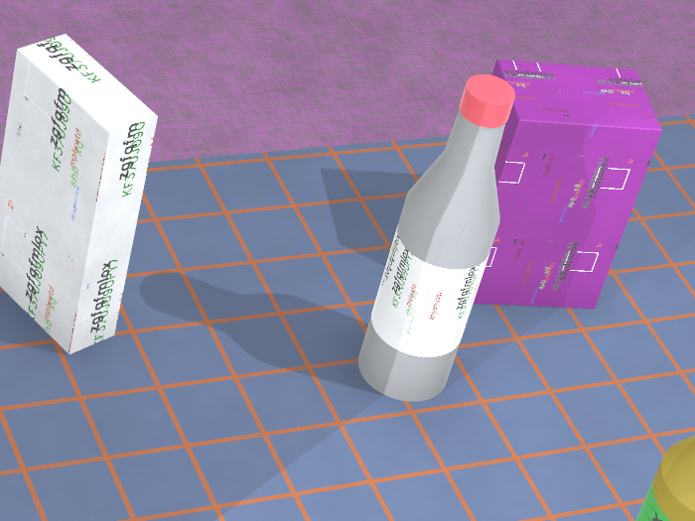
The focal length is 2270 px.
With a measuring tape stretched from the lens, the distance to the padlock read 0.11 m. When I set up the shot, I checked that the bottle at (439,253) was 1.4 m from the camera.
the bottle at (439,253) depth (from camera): 1.4 m
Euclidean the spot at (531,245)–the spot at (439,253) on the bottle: 0.16 m
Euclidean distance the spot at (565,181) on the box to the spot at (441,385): 0.16 m
